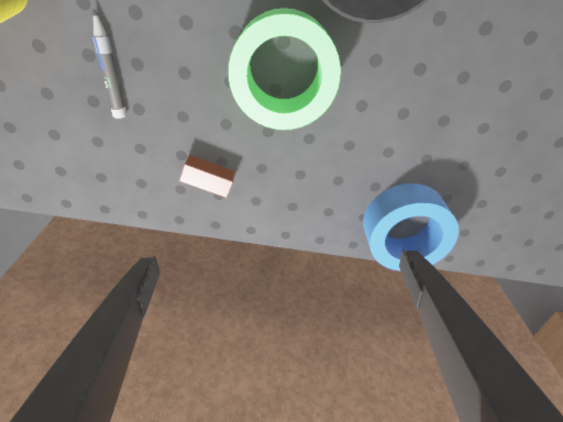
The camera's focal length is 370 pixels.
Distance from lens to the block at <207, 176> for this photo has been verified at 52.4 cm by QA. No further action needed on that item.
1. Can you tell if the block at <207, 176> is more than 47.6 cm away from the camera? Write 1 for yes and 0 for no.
1
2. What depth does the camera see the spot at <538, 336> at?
It's 193.2 cm away.
